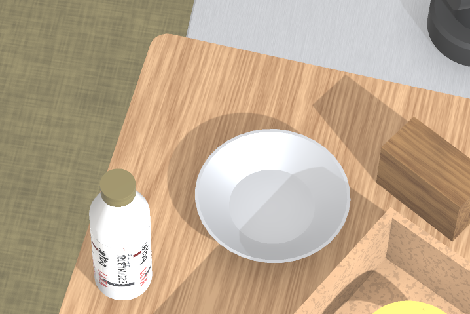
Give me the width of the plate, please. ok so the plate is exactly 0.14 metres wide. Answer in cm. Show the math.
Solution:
Actual span ≈ 14.0 cm (given)
So the width is 14.0 cm.
